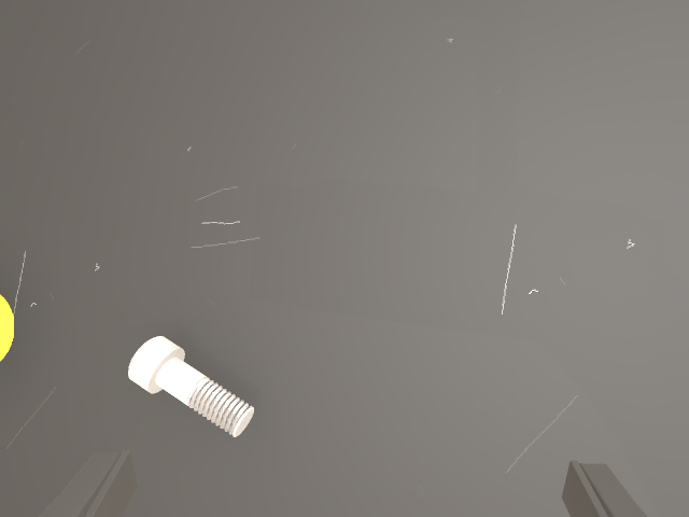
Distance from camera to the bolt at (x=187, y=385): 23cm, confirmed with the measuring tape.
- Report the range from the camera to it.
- 23cm
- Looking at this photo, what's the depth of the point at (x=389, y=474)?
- 22.7cm
